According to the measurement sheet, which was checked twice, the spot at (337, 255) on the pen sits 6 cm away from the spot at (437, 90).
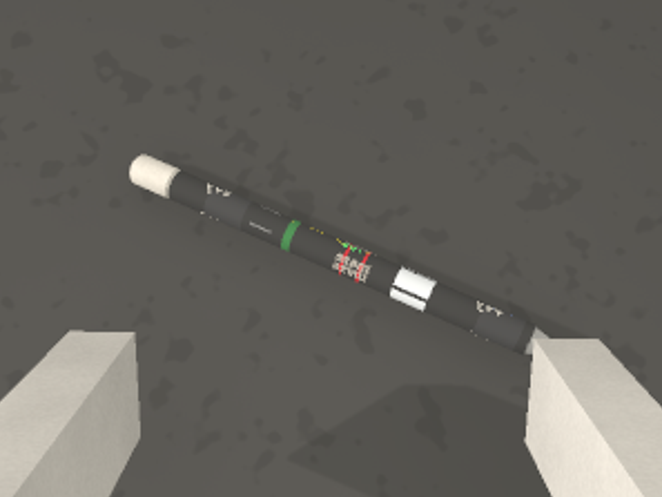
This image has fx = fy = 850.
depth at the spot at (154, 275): 21 cm.
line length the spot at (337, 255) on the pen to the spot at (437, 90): 6 cm.
